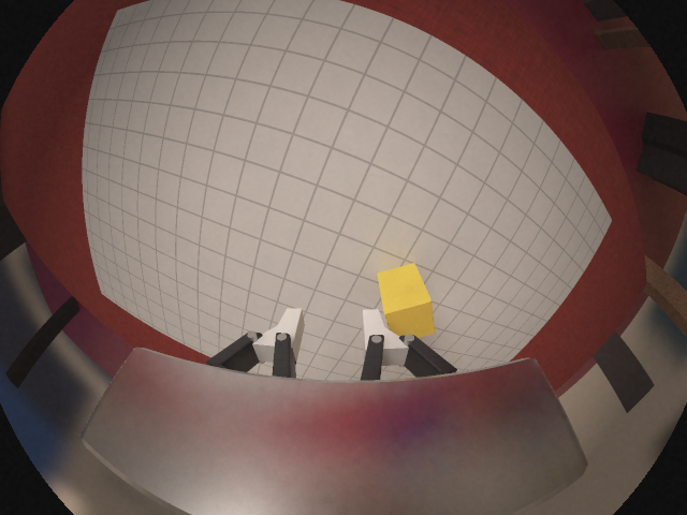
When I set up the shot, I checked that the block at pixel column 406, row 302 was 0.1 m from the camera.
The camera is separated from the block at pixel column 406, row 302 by 0.1 m.
